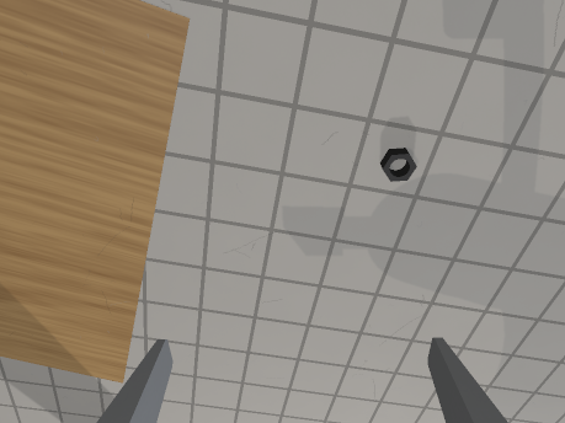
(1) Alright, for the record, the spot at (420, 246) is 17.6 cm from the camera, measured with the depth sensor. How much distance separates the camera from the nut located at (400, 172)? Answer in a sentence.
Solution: Relative to the camera, the nut located at (400, 172) sits at a depth of 15.3 cm.
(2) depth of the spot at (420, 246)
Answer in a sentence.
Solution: The spot at (420, 246) sits 17.6 cm from the camera.
